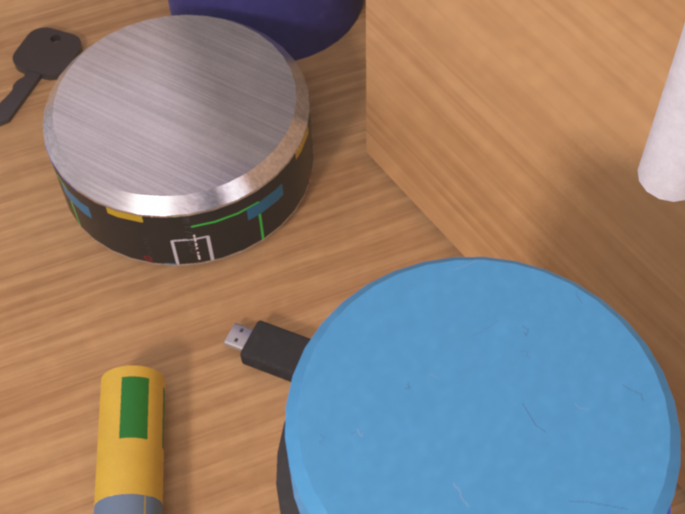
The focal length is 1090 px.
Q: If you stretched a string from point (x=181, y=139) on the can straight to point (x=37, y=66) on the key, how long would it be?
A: 9.4 cm.
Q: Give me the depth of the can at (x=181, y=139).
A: 33.7 cm.
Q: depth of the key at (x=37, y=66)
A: 40 cm.
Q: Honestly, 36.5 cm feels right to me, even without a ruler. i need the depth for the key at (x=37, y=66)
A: 40 cm.
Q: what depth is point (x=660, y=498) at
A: 15.7 cm.
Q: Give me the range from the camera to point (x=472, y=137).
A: 30.5 cm.
